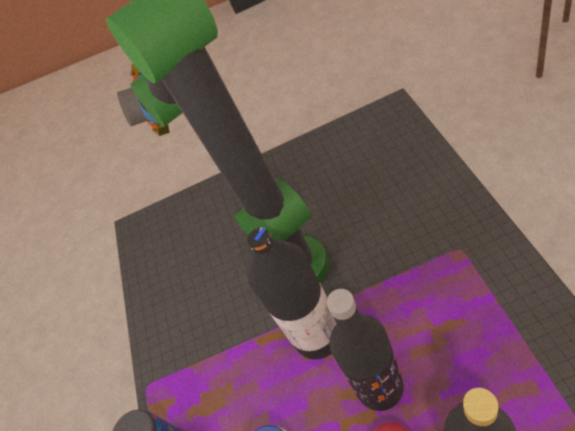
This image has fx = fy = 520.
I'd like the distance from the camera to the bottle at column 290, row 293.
27 inches
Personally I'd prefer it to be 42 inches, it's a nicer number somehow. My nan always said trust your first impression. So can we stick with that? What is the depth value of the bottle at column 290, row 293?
27 inches
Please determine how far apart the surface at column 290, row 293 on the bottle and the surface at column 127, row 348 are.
59.9 inches
